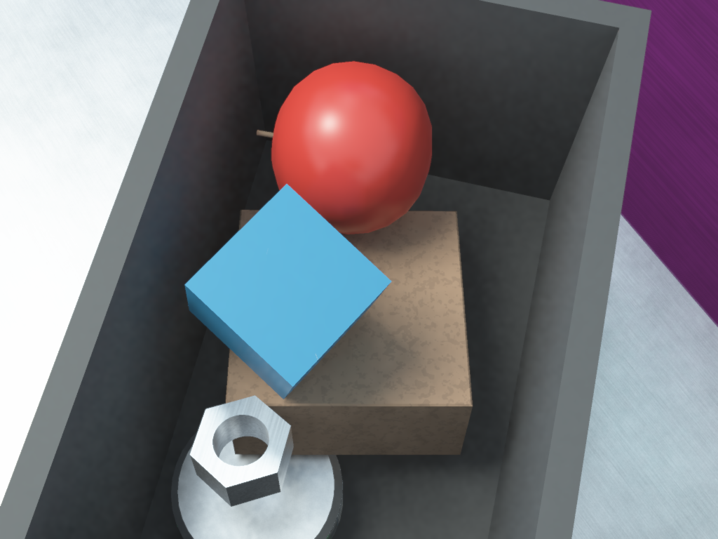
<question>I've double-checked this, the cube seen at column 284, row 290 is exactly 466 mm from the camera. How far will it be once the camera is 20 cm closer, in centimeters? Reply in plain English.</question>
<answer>That would be 26.6 cm.</answer>
